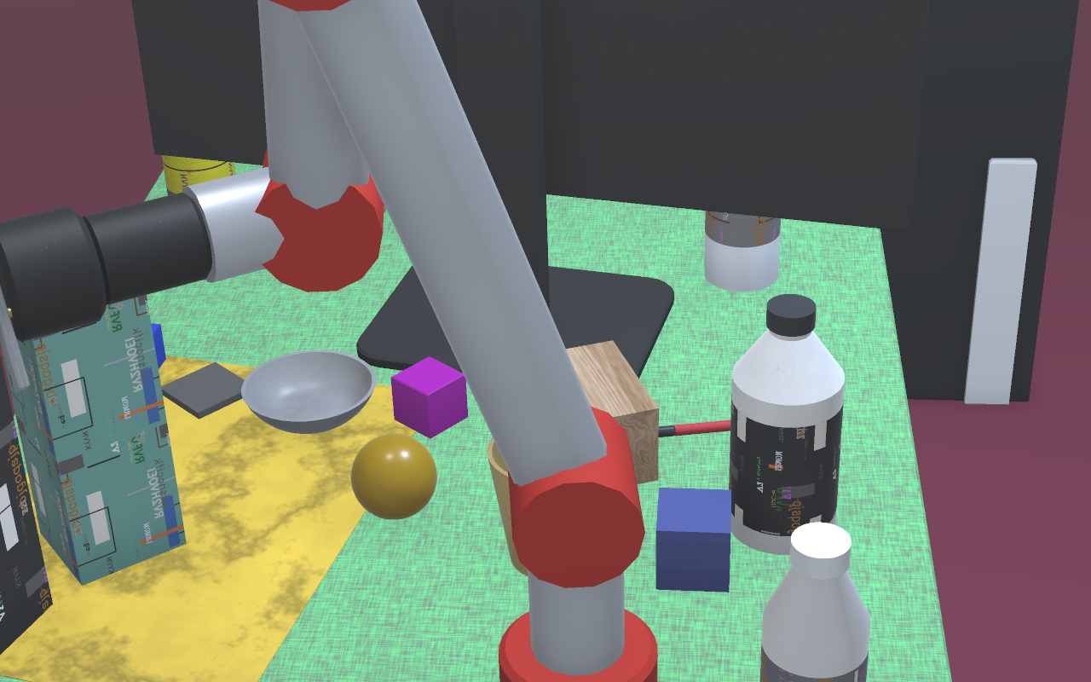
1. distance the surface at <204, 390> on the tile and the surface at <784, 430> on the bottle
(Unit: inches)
approx. 18.1 in
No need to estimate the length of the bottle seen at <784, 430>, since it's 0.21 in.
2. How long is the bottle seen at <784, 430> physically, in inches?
That 0.21 in doesn't fit this picture. I'd estimate 6.7 in.
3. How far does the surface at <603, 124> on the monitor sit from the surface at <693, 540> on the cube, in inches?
approx. 13.5 in
